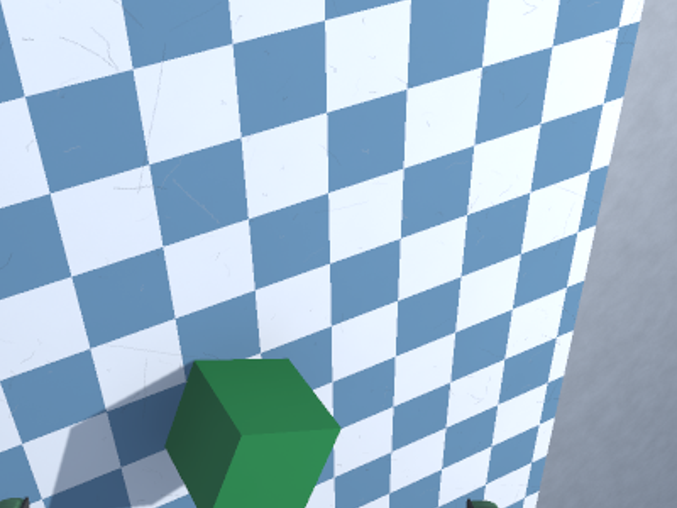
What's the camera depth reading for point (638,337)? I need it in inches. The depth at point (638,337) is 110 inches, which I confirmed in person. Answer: 110
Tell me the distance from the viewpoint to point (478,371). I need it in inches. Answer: 20.8
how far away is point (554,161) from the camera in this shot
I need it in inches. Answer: 18.1
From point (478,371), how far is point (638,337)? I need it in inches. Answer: 95.7
